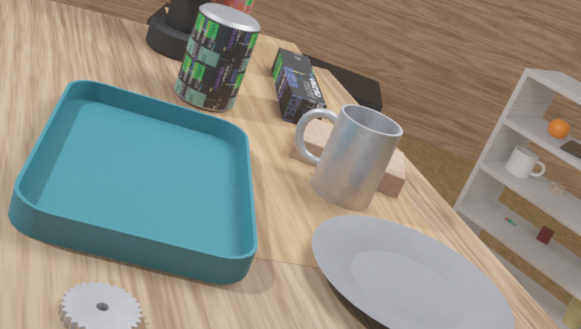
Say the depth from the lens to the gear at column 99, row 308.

The gear at column 99, row 308 has a depth from the camera of 472 mm.

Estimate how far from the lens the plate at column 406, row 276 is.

Seen from the camera, the plate at column 406, row 276 lies at a depth of 656 mm.

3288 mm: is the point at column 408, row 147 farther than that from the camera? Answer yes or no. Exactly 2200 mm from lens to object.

No.

